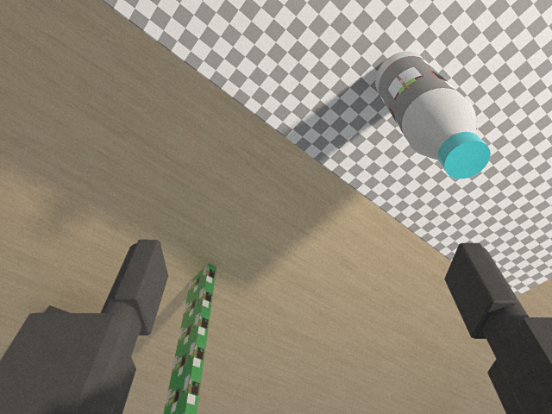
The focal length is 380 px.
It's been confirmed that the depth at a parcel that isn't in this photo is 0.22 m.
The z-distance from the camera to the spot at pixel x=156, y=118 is 1.13 m.
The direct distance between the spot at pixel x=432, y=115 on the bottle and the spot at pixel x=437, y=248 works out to 0.31 m.
